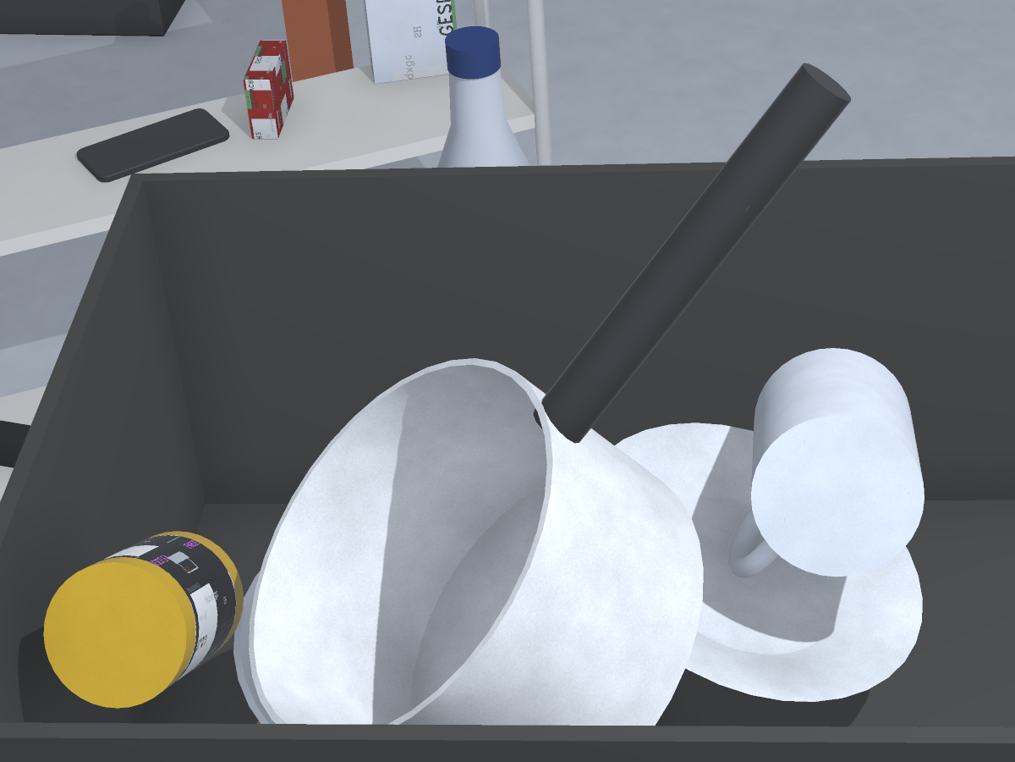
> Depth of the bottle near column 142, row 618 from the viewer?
About 87.3 centimetres
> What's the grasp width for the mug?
About 7.8 centimetres
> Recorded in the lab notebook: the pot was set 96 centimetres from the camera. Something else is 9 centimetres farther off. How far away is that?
105 centimetres
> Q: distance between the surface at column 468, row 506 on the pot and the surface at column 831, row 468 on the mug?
About 16.4 centimetres
